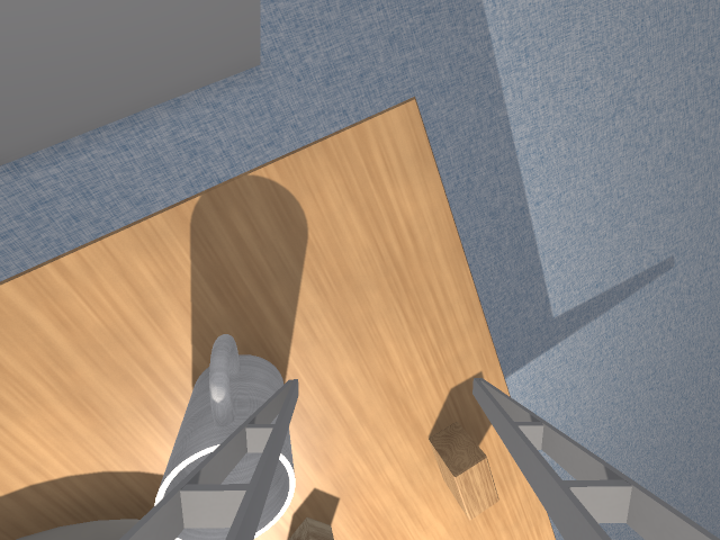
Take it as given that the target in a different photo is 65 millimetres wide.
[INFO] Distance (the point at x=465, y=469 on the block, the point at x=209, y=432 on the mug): 228 millimetres
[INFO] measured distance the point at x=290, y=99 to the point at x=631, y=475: 2551 millimetres
